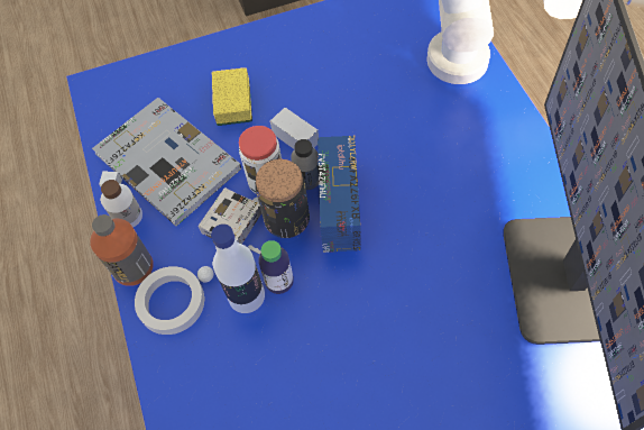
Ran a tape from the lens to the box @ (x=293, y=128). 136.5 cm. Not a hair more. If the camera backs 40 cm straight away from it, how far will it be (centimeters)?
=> 176.5 cm
